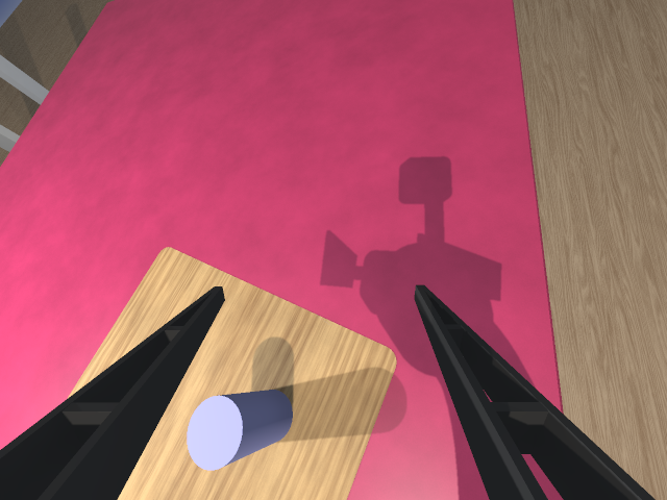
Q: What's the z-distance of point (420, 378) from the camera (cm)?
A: 22.1 cm
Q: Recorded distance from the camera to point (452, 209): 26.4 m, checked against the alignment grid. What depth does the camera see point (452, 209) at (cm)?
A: It looks closer to 26.4 cm, so I'd double-check that 26.4 m.
